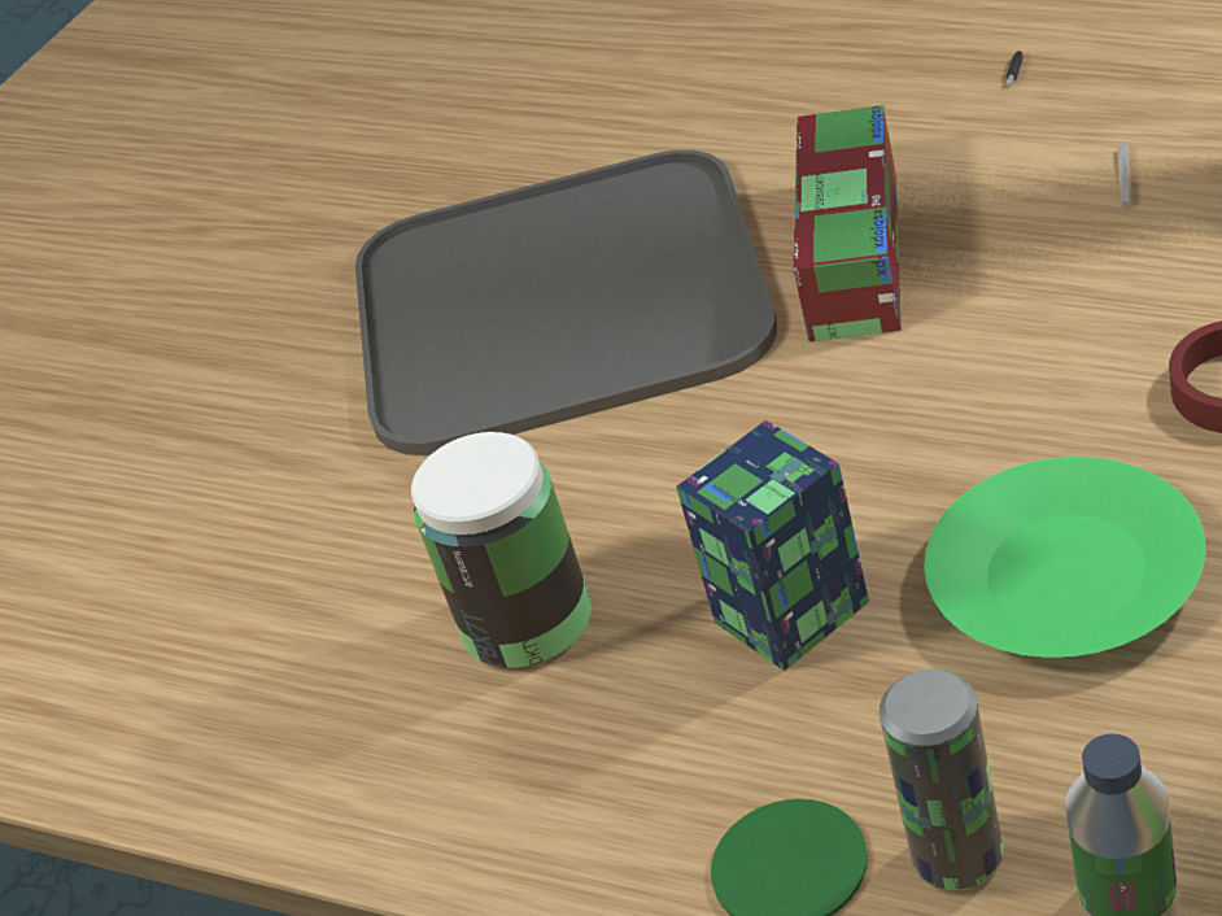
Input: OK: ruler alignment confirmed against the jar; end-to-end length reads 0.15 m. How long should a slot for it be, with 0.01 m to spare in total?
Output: That comes to 0.16 m.
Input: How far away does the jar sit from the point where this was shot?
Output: The camera is 1.36 m from the jar.
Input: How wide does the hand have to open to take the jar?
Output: 0.08 m wide.
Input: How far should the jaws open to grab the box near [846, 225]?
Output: 0.07 m wide.
